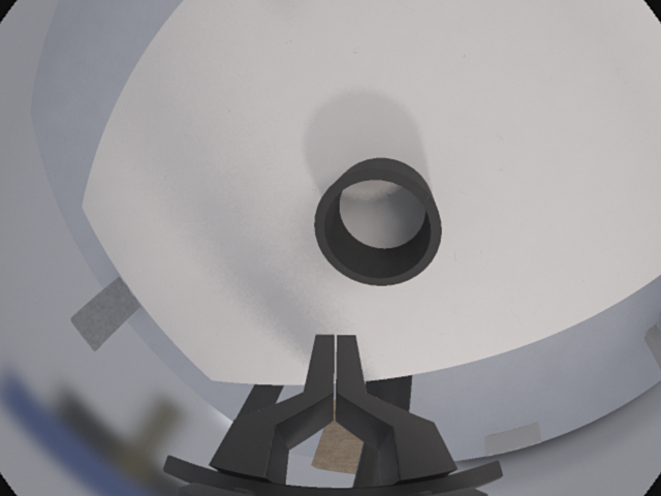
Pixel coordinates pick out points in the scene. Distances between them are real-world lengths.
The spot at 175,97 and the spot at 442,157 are 27.9 centimetres apart.
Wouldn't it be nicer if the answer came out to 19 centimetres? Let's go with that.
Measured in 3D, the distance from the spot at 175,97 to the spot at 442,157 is 27.9 centimetres.
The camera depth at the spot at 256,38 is 15.8 centimetres.
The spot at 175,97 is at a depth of 20.2 centimetres.
